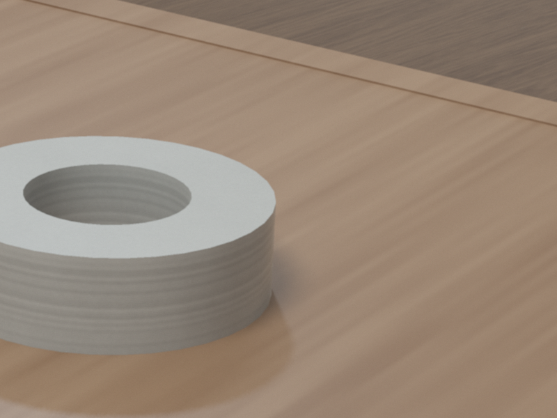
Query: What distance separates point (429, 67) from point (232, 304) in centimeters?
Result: approximately 326.6 centimeters
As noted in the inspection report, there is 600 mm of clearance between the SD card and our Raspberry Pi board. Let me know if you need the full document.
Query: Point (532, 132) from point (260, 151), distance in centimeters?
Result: approximately 6.5 centimeters
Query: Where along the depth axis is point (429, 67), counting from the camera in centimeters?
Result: approximately 376.5 centimeters
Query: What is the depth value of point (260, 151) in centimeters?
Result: approximately 60.8 centimeters
